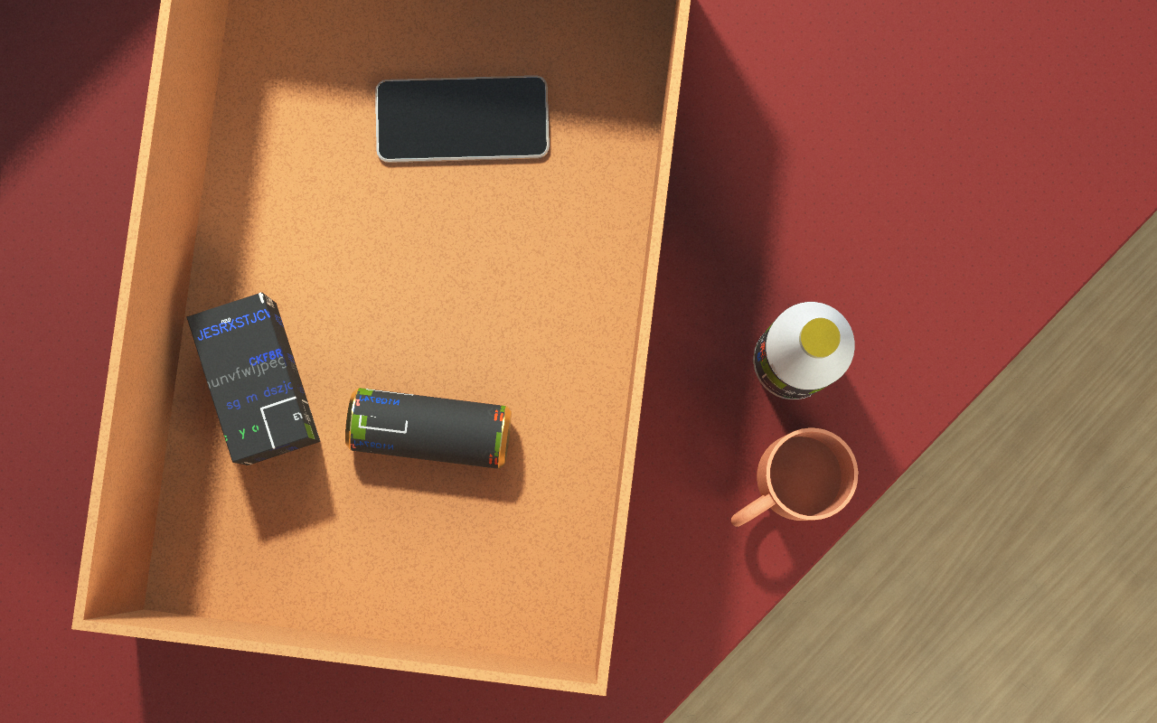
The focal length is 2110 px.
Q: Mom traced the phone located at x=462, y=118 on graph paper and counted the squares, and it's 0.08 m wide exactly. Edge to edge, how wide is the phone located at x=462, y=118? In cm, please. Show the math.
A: Actual span = 8.0 cm (your figure)
Answer: 8.0 cm
